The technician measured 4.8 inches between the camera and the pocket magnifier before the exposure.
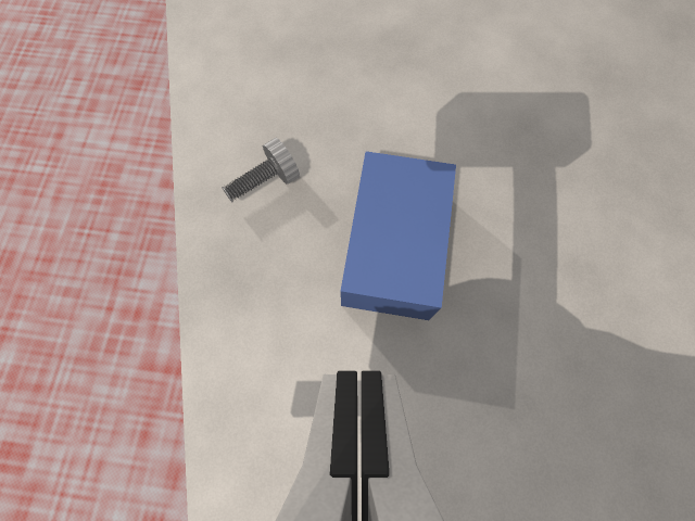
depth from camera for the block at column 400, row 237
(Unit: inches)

6.3 inches.

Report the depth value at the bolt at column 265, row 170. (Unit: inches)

7.2 inches.

